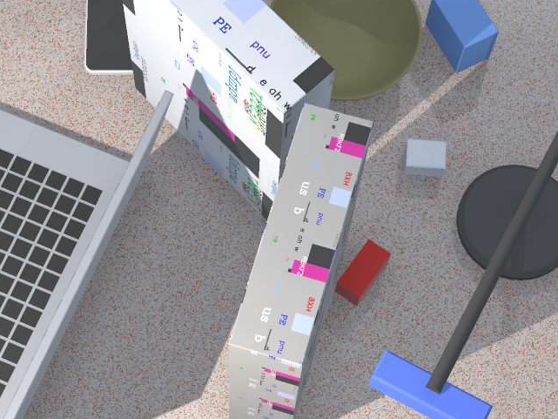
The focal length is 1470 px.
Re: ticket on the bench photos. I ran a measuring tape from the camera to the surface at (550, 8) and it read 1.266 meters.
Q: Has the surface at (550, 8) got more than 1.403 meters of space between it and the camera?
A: no
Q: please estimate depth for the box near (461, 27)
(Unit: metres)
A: 1.202 meters
